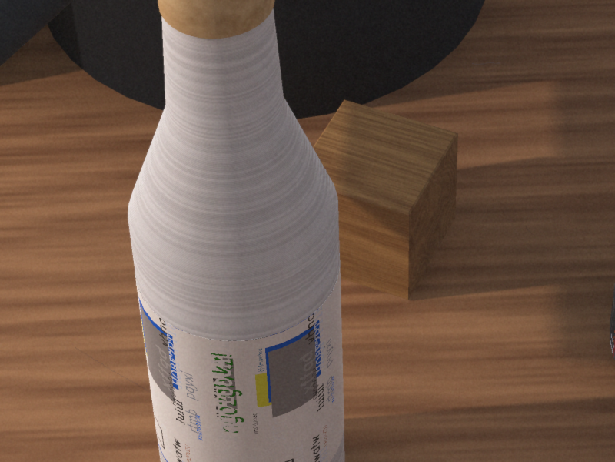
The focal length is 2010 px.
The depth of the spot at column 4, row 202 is 77 cm.
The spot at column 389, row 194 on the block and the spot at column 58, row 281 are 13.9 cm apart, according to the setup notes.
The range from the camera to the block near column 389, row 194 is 75.2 cm.
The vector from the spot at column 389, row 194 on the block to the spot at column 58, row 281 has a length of 13.9 cm.
